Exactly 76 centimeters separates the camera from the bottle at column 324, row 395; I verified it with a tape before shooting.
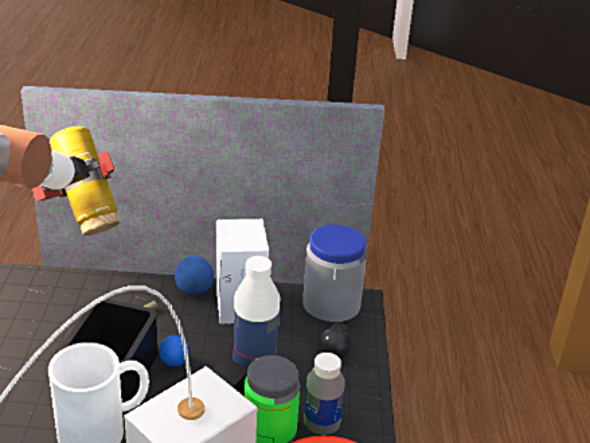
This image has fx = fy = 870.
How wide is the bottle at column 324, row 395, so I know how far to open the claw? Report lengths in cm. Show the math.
Distance = 76.0 cm (given)
Opposite edges: (307, 392), (343, 395)
Span in the image = √((343 − 307)² + (395 − 392)²) = 36 px
True span = distance × span in the image ÷ focal length = 76.0 × 36 ÷ 870 = 3.1 cm
